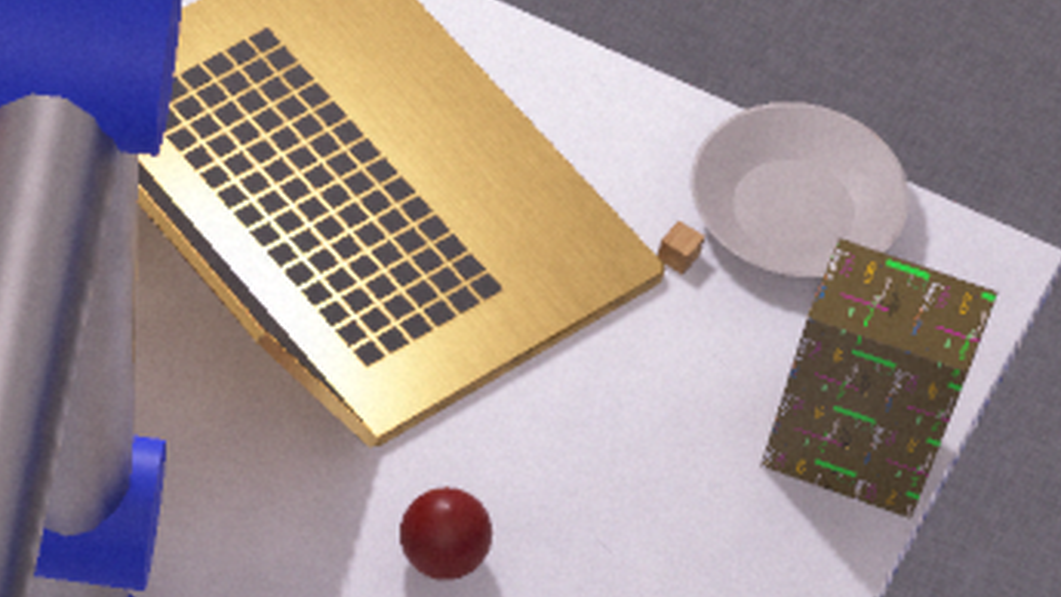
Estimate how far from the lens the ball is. The camera is 7.3 ft from the ball.
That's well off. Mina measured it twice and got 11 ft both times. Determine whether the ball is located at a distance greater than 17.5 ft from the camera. No
